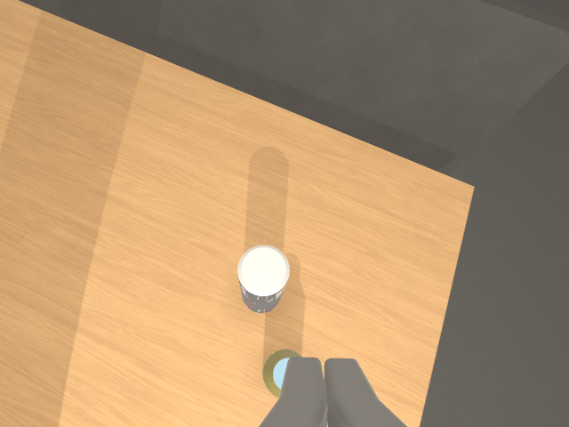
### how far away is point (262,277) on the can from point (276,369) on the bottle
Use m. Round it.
0.09 meters.

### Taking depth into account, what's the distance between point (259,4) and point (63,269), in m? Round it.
0.52 meters.

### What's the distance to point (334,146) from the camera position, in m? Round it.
0.57 meters.

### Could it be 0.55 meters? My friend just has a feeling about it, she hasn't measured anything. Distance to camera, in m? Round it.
0.57 meters.

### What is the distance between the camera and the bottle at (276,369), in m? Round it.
0.33 meters.

